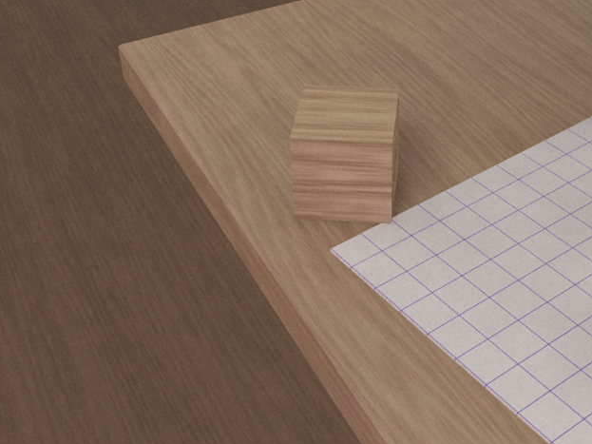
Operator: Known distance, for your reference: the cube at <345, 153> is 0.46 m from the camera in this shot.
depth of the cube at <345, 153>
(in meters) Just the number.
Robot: 0.46
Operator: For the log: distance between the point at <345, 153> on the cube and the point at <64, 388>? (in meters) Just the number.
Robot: 0.943
